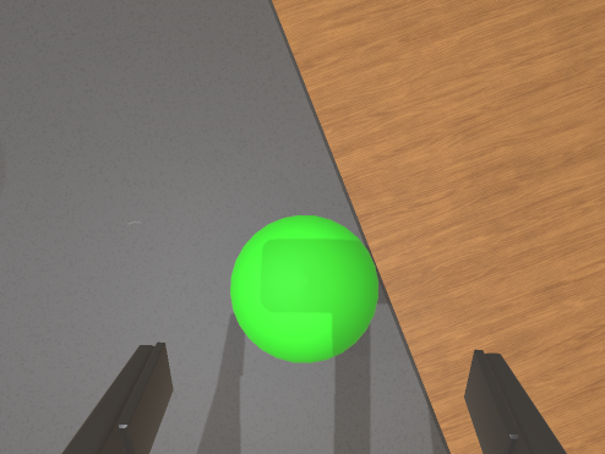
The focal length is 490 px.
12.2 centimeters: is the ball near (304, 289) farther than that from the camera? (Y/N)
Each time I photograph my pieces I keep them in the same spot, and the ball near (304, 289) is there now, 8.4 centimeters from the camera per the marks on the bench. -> N
